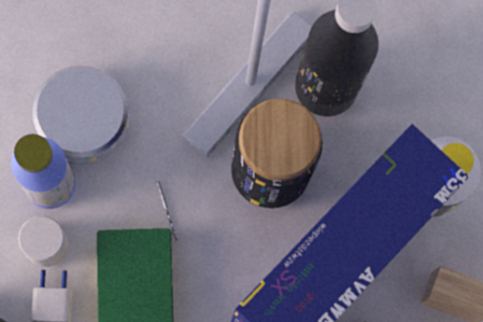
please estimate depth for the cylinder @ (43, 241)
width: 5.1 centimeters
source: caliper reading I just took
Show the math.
True size ≈ 5.1 cm (given)
Edges: (25, 253), (61, 229)
Size in pixels = √((61 − 25)² + (253 − 229)²) = 43 px
Focal length ≈ 1340 px
Distance = focal length × true size / size in pixels = 1340 × 5.1 / 43 = 158.9 cm
